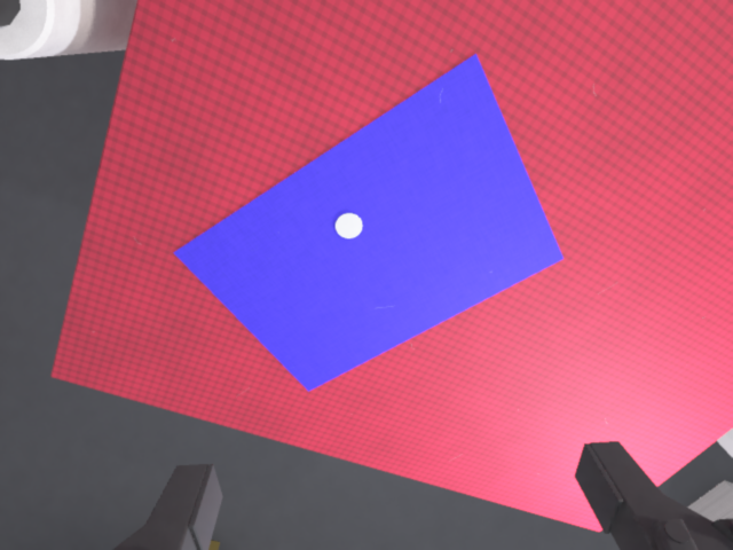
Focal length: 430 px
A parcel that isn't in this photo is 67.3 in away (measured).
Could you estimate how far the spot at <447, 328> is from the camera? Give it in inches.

roughly 18.7 in

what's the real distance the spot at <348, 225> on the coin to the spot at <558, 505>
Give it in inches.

roughly 22.5 in

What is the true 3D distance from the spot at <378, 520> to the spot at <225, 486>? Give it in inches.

roughly 26.7 in

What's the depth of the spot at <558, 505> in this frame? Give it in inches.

roughly 26 in

